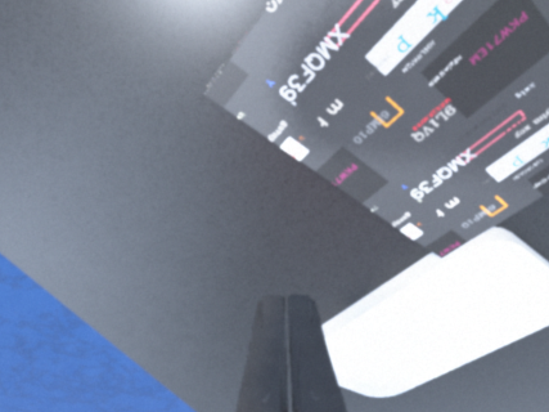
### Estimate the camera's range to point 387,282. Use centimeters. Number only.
37.3

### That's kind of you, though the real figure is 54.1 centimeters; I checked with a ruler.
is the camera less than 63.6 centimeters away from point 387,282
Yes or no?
yes

